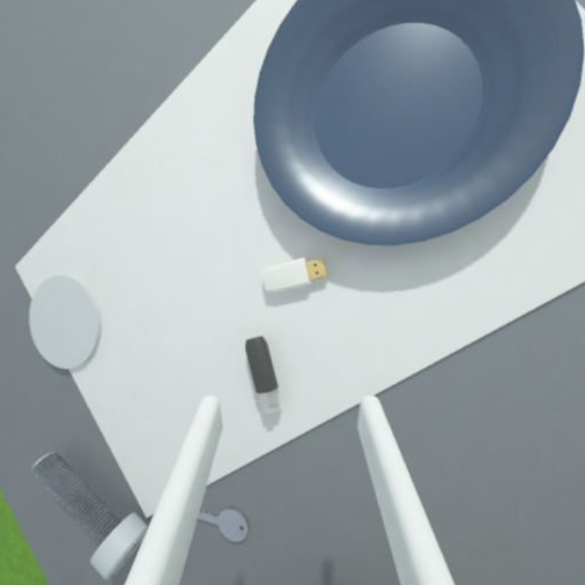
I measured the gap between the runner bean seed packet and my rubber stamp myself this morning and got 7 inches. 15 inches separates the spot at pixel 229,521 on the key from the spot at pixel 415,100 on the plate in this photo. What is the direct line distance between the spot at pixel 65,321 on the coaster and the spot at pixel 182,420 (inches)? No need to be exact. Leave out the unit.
7

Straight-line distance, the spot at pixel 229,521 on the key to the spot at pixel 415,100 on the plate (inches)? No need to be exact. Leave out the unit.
15

